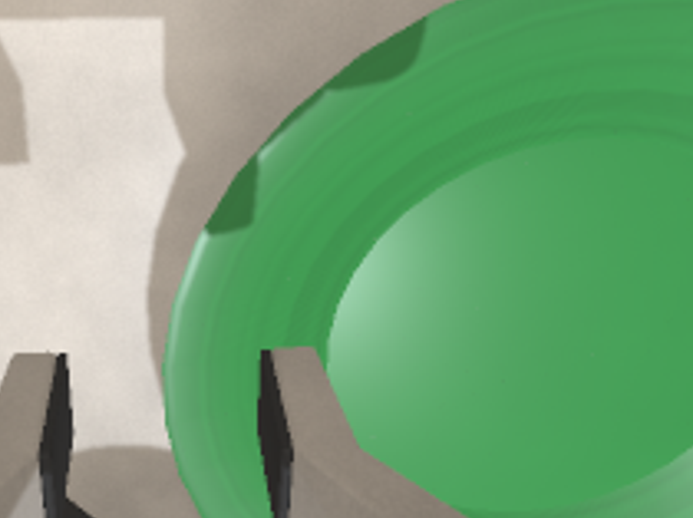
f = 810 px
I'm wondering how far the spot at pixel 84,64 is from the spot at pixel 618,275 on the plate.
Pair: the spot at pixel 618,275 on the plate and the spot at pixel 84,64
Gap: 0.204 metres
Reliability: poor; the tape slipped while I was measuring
Close to 0.143 metres.
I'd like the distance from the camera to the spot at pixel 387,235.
0.206 metres or so.
